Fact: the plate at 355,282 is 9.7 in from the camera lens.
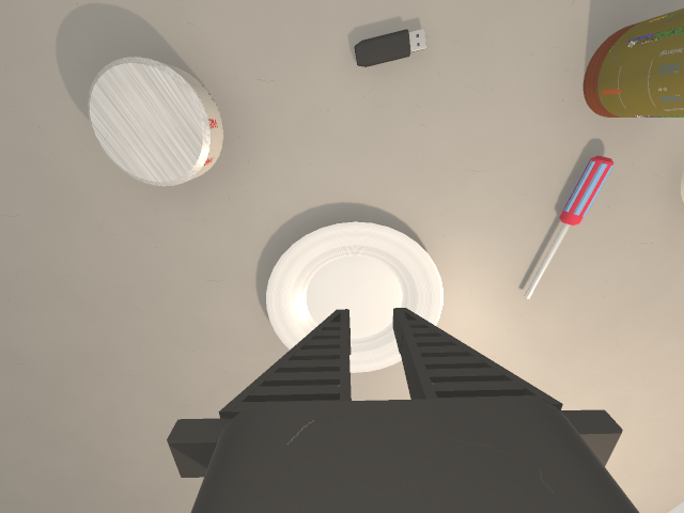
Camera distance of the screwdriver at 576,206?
8.3 in

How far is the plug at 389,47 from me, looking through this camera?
7 in

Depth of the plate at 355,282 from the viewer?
9.7 in

